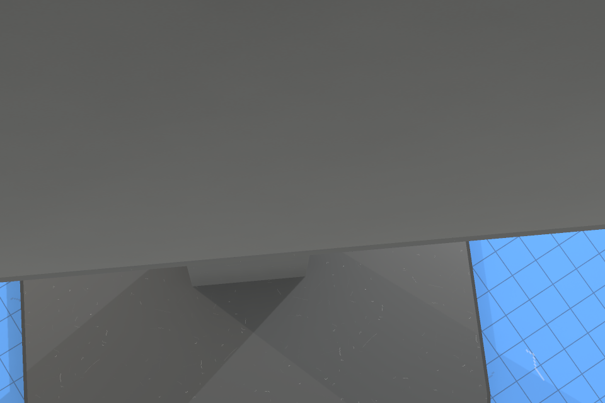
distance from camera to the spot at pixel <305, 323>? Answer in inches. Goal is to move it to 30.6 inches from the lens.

Roughly 22 inches.

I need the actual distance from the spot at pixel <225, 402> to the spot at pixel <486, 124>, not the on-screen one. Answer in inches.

Roughly 10.2 inches.

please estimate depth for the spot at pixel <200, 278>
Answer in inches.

Roughly 21.5 inches.

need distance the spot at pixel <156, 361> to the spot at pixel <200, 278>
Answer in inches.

Roughly 1.8 inches.

